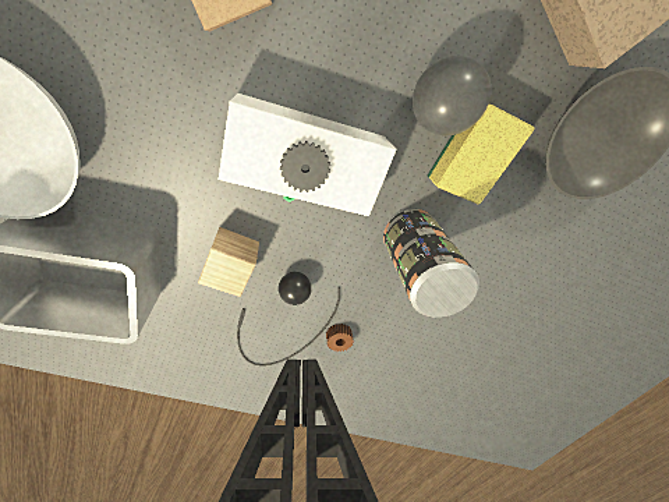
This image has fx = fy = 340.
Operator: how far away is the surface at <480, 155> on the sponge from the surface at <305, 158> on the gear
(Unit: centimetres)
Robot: 17.8
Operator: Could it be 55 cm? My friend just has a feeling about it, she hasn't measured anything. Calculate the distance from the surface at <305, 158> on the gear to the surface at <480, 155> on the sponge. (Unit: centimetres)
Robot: 17.8
